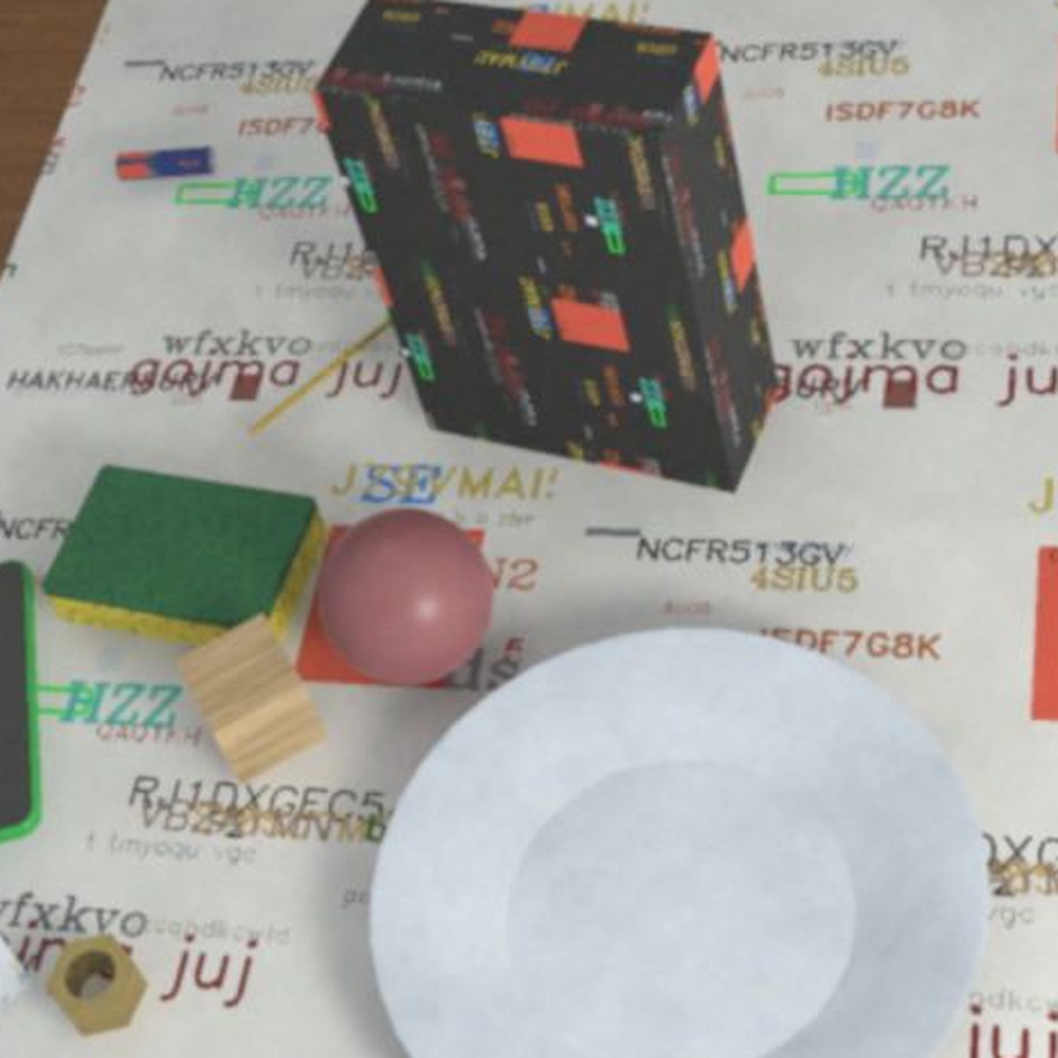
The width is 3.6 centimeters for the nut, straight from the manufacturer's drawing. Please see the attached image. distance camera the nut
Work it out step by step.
Physical size: about 3.6 cm (your figure)
Opposite edges: (62, 1009), (130, 960)
Apparent size = sqrt((130 - 62)^2 + (1009 - 960)^2) = 84 px
Focal length: about 2500 px
Distance = focal length * physical size / apparent size = 2500 * 3.6 / 84 = 107.1 cm
